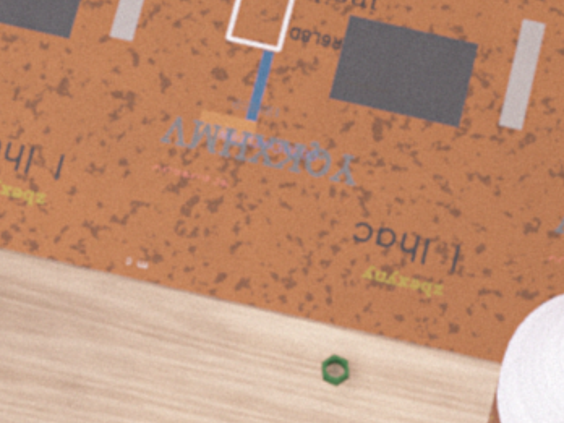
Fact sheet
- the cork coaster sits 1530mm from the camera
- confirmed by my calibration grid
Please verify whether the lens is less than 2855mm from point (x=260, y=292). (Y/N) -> Y
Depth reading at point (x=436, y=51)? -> roughly 2093mm
